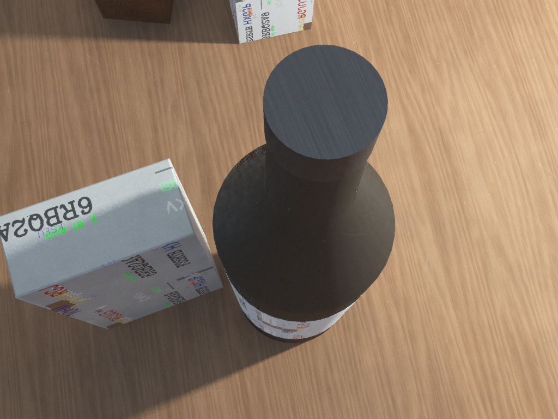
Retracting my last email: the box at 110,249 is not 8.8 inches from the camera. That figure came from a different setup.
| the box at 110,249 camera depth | 11.1 inches |
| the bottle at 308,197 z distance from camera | 7 inches |
